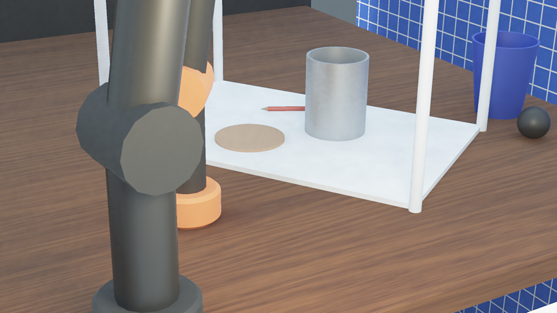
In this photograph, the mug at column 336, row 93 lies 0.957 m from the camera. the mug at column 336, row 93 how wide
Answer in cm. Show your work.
Distance from the camera = 95.7 cm (your figure)
Opposite edges: (305, 92), (366, 95)
Apparent size = sqrt((366 - 305)^2 + (95 - 92)^2) = 61 px
Focal length ≈ 890 px
Actual size = distance from the camera * apparent size / focal length = 95.7 * 61 / 890 = 6.6 cm
